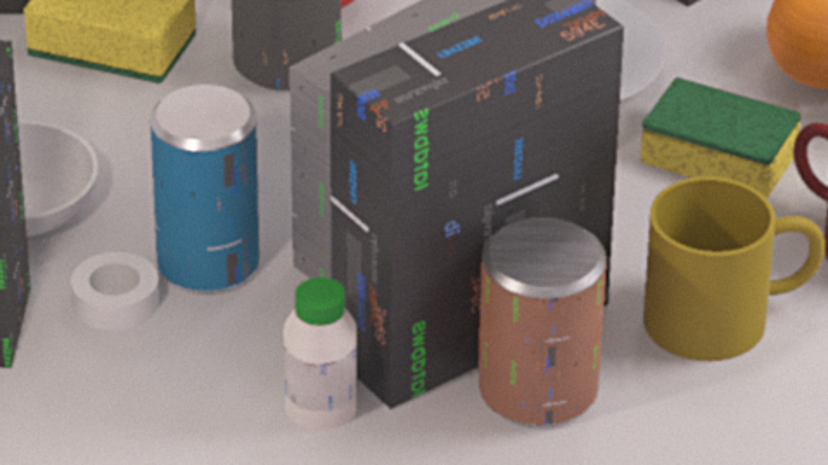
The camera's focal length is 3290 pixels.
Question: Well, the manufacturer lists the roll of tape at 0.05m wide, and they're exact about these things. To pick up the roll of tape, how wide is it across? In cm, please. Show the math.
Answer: Actual size ~ 5.0 cm, as given
So the width is 5.0 cm.
